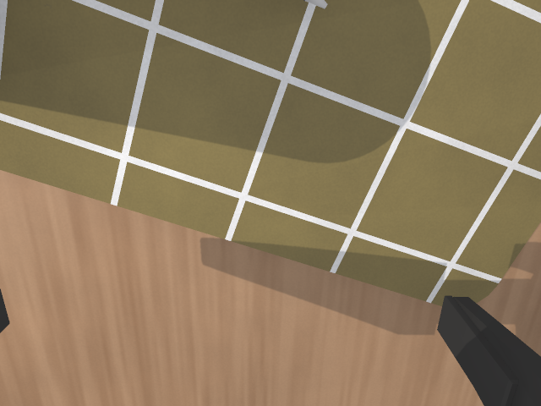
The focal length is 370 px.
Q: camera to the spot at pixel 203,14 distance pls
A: 0.112 m
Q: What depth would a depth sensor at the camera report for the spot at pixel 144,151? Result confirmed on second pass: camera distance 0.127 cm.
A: It looks closer to 0.127 m, so I'd double-check that 0.127 cm.
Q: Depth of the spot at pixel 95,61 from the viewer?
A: 0.116 m
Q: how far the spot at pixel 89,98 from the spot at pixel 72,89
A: 0.006 m
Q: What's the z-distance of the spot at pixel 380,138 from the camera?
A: 0.127 m
